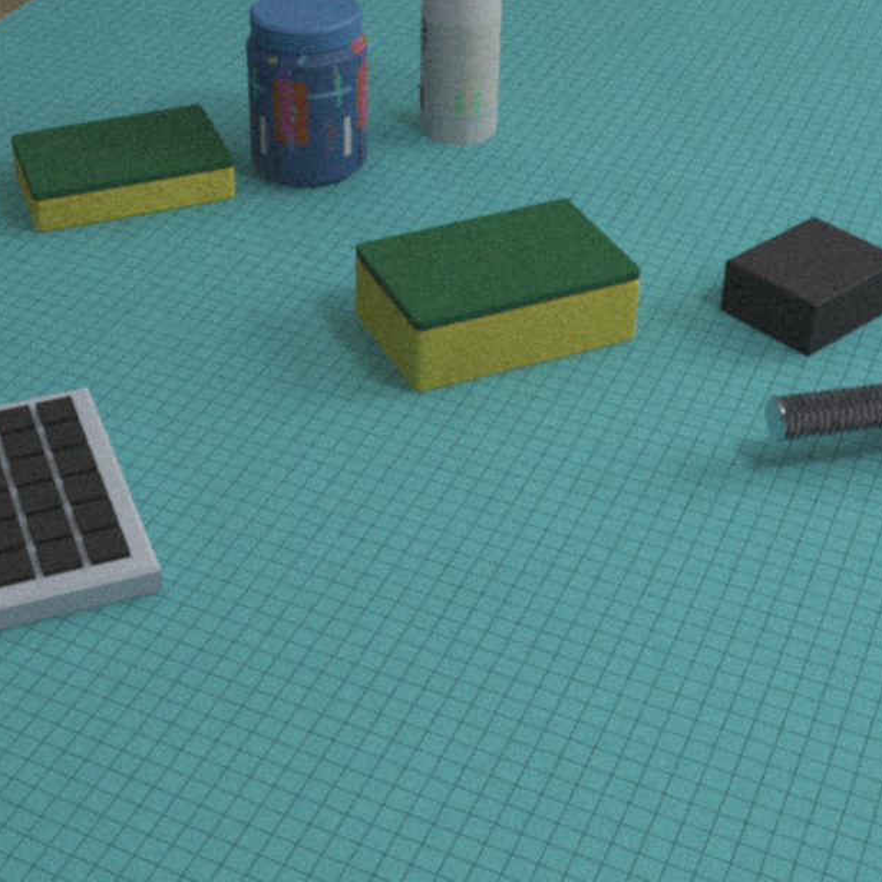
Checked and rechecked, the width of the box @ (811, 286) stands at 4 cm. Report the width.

4 cm, as you mentioned.

